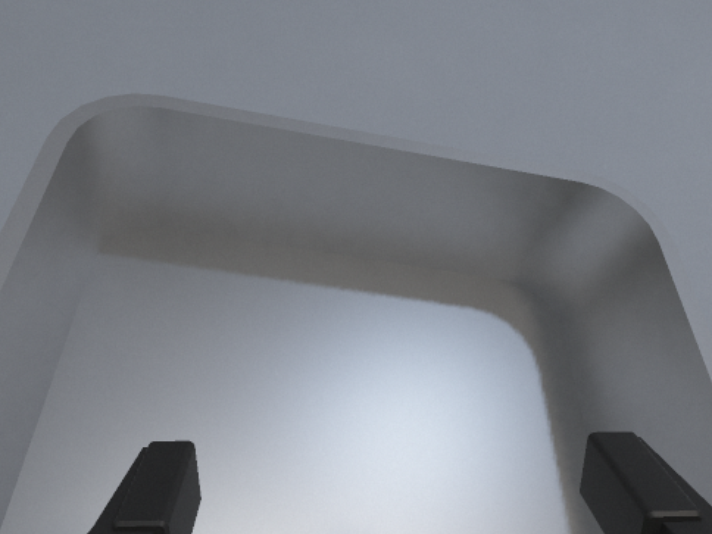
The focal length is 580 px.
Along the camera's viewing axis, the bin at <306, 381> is 7 inches out.
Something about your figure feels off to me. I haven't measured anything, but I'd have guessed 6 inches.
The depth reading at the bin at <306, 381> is 7 inches.
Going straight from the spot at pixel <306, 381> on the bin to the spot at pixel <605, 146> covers 8 inches.
